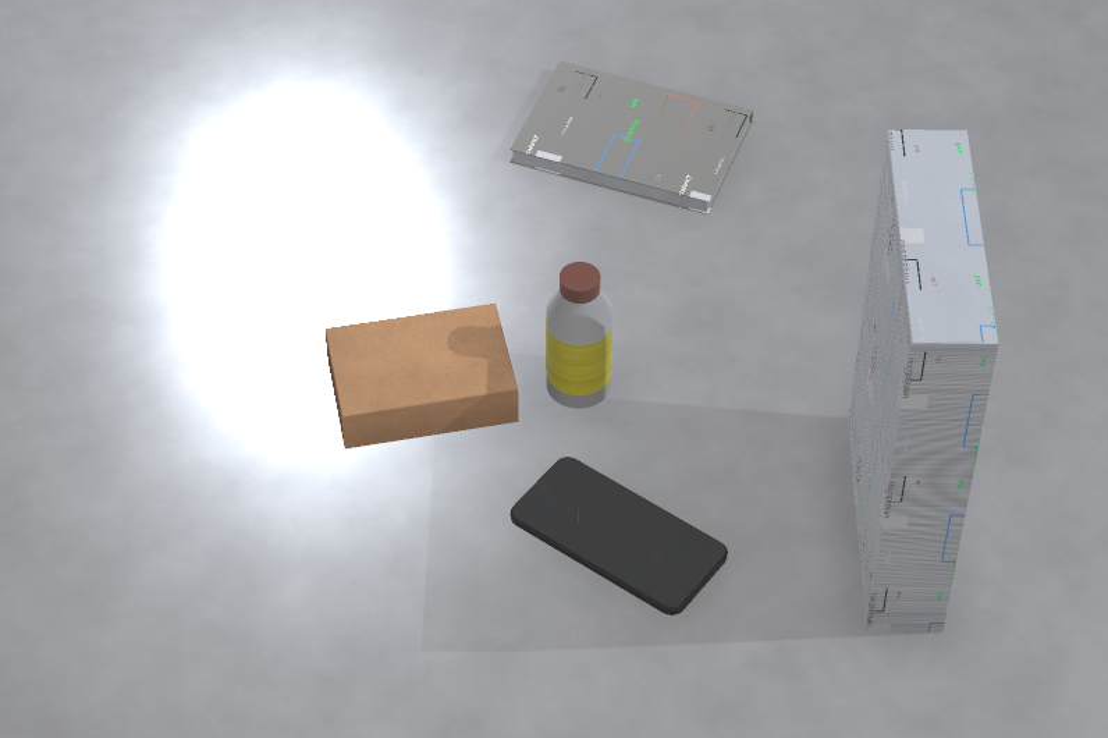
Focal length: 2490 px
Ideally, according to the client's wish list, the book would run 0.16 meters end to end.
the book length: 0.18 meters.
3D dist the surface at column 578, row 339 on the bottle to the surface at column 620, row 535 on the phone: 0.15 meters.
